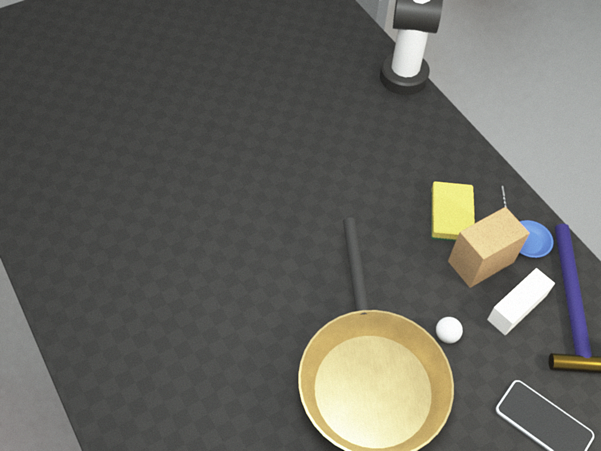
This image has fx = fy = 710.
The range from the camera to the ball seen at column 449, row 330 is 1.159 m.
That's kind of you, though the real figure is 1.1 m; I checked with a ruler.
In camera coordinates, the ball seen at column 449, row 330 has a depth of 1.1 m.
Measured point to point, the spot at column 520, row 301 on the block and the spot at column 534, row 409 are 0.166 m apart.
